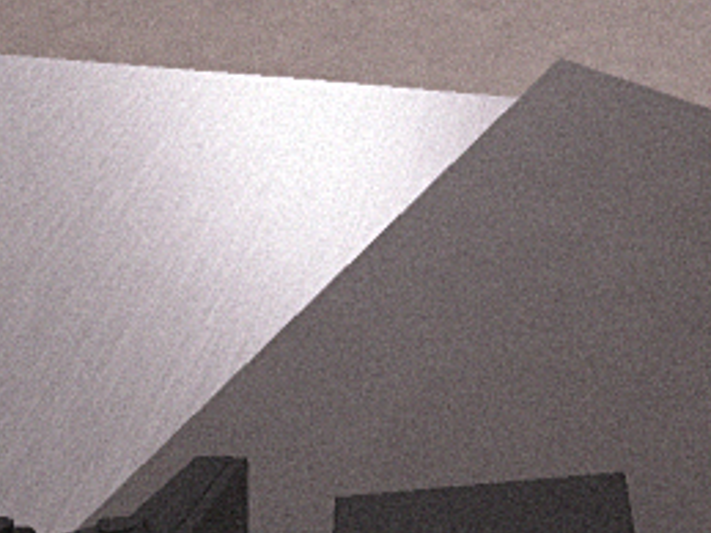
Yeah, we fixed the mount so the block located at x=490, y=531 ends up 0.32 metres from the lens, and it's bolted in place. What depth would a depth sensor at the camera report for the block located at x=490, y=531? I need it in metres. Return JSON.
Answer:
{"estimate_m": 0.32}
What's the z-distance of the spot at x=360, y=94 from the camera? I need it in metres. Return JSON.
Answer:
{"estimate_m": 0.55}
